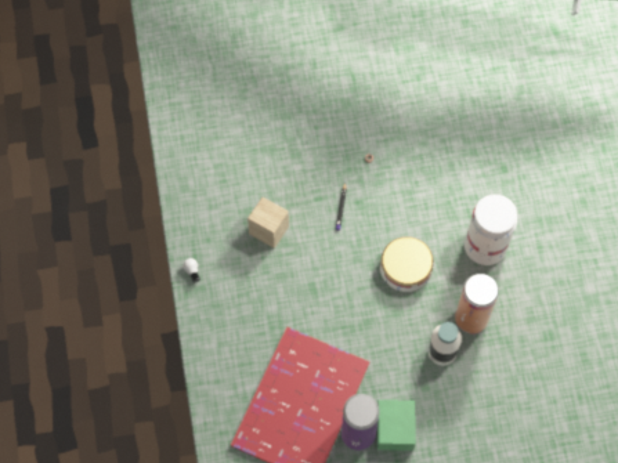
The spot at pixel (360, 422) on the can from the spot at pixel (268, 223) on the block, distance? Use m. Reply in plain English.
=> That's roughly 0.38 m.
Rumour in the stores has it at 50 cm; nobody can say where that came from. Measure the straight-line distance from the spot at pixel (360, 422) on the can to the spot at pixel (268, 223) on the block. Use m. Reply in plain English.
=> 0.38 m or so.
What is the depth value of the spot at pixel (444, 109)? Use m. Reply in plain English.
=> The depth is 2.25 m.
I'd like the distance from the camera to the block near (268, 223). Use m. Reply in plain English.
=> Around 2.09 m.
